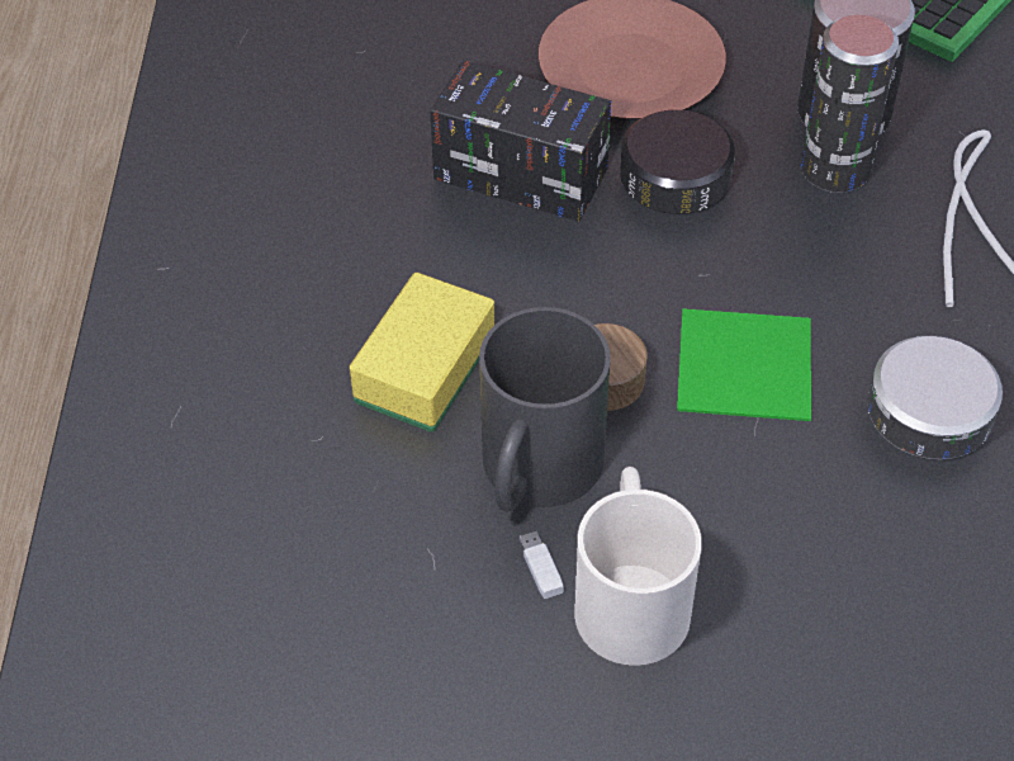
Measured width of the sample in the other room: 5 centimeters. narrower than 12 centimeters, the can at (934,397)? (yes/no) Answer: yes
